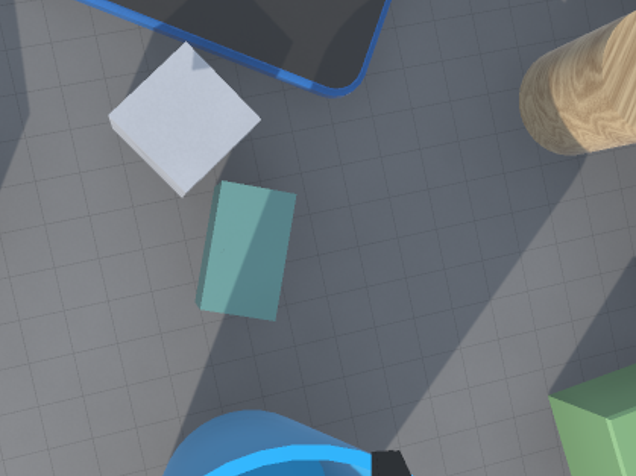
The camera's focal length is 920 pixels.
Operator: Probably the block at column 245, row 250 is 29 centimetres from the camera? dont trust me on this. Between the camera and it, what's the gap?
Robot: 25.2 centimetres
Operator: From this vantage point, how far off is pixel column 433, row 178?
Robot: 29.4 centimetres
